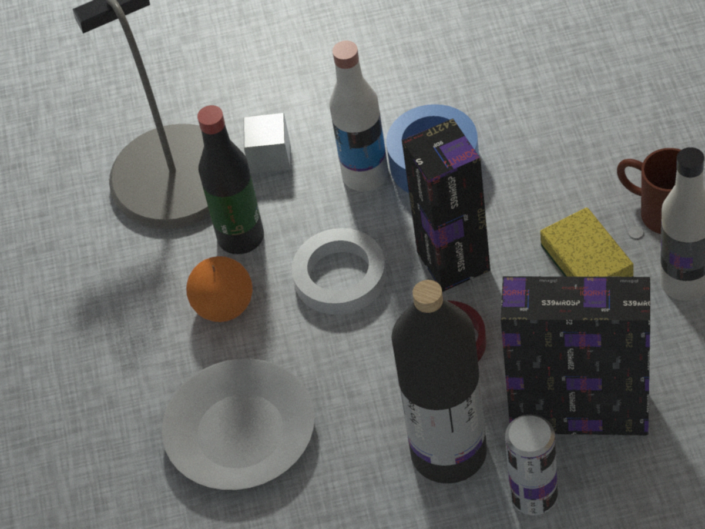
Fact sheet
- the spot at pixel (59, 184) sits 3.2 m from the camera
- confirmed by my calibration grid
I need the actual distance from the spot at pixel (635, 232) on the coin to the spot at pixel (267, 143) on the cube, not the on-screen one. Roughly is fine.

About 0.6 m

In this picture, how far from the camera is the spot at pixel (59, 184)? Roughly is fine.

3.2 m

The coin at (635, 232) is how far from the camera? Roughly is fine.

About 3 m

